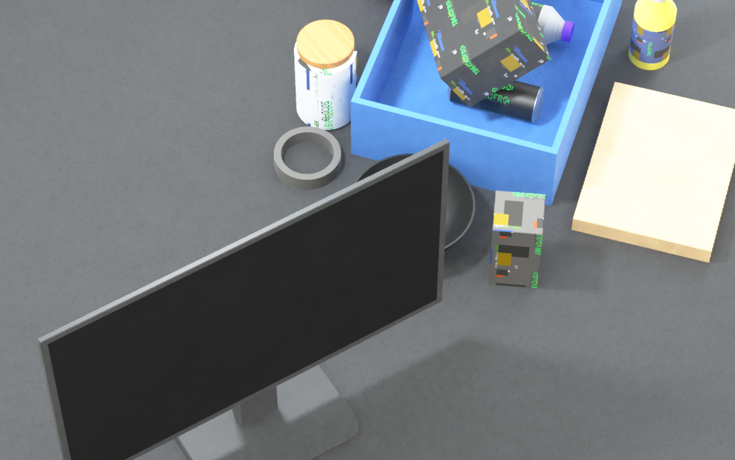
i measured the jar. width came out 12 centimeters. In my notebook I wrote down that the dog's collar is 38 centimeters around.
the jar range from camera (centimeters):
447
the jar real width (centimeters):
12
